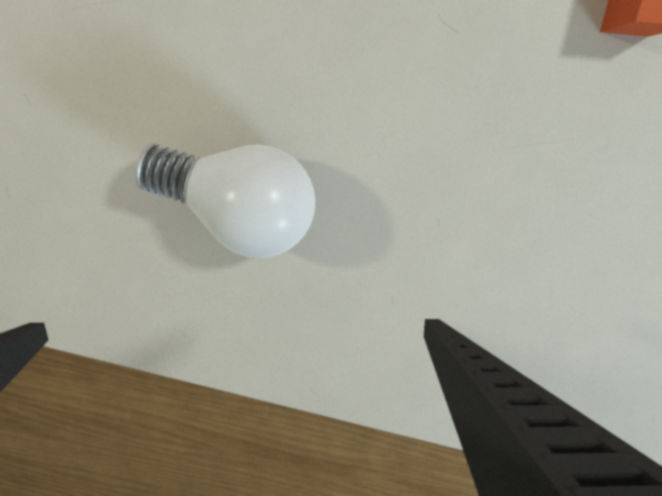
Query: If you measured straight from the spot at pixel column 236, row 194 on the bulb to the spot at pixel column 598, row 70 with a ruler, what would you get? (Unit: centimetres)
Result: 20
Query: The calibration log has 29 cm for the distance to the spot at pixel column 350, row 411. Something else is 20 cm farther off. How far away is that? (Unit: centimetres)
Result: 49
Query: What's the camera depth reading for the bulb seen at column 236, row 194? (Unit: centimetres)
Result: 18
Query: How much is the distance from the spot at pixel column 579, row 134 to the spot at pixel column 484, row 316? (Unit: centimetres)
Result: 12
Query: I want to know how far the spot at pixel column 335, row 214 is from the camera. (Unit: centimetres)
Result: 24
